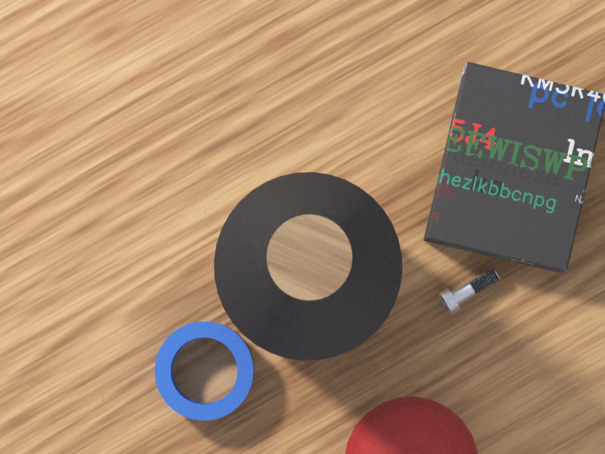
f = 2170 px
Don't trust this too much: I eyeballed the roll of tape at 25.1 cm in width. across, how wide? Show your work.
Distance ≈ 104.0 cm
Opposite edges: (155, 371), (253, 371)
Span in pixels = 253 - 155 = 98 px
Physical span = distance × span in pixels / focal length = 104.0 × 98 / 2170 = 4.7 cm
